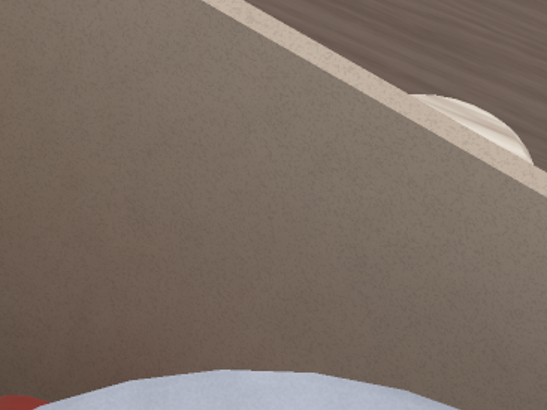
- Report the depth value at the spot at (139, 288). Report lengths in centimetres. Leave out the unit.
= 107.3
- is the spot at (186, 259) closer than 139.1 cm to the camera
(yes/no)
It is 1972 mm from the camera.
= No
